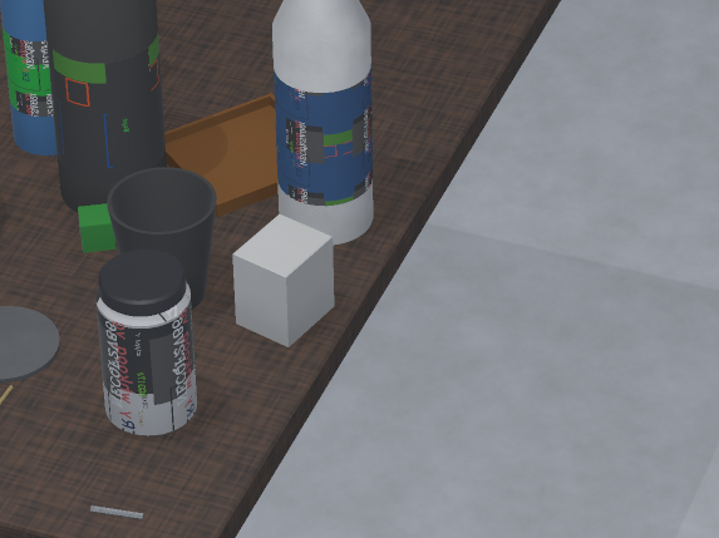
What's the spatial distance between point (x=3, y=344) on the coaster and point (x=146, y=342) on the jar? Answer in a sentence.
The vector from point (x=3, y=344) on the coaster to point (x=146, y=342) on the jar has a length of 0.2 metres.

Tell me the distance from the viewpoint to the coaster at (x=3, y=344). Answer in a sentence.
The distance from the camera to the coaster at (x=3, y=344) is 2.5 metres.

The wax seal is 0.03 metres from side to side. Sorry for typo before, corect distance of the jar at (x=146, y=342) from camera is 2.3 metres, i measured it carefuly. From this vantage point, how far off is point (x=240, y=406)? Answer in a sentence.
Point (x=240, y=406) is at a depth of 2.4 metres.

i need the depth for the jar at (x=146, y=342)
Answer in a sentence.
The distance between the lens and the jar at (x=146, y=342) is 2.3 metres.

